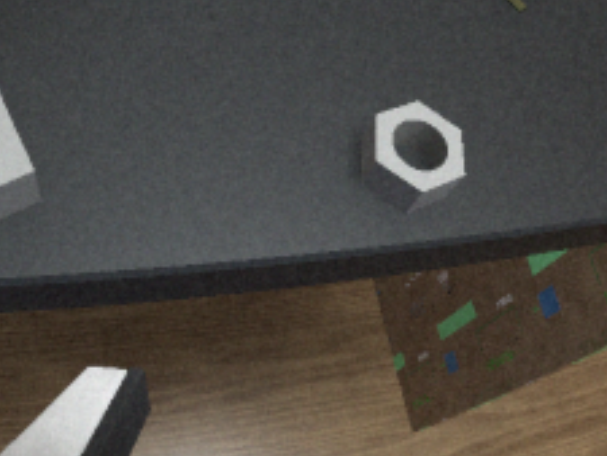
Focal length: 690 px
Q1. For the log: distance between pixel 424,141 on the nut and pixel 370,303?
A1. It comes to 906 mm.

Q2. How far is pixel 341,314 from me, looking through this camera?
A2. 1115 mm or so.

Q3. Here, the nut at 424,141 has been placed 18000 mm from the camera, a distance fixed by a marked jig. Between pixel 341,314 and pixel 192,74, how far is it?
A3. Somewhere around 900 mm.

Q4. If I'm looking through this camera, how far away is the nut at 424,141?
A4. 18000 mm can't be right. It looks like about 245 mm.

